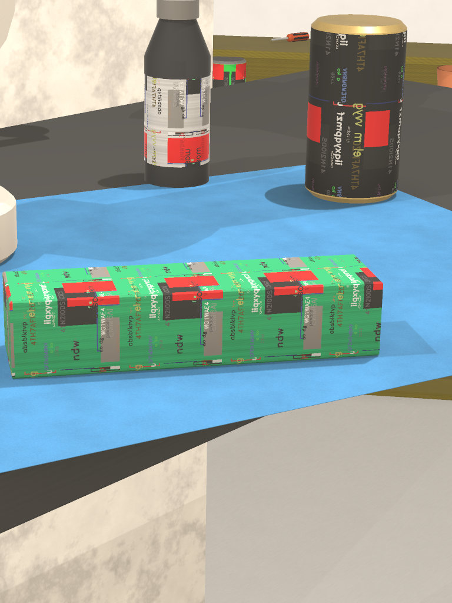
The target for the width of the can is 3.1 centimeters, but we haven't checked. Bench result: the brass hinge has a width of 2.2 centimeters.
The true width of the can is 6.5 centimeters.
